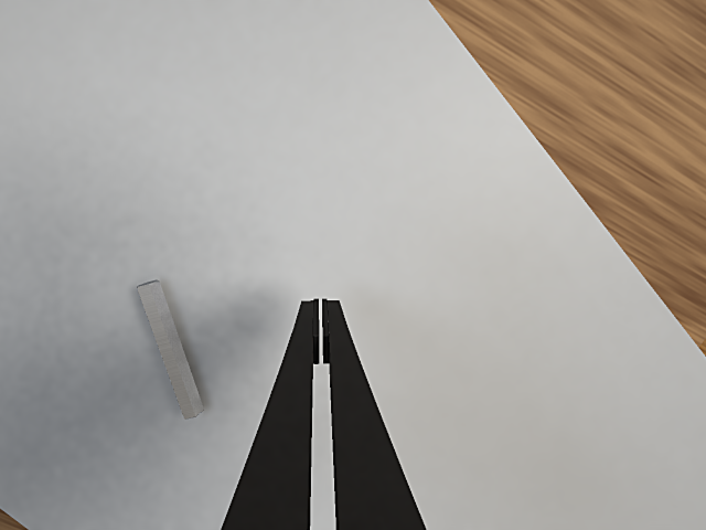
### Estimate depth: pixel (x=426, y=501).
about 14 centimeters

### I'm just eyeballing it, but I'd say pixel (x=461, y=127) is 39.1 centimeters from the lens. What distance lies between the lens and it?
about 11.5 centimeters

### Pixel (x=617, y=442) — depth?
about 14.1 centimeters

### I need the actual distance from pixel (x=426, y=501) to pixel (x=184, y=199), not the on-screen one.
about 13.6 centimeters

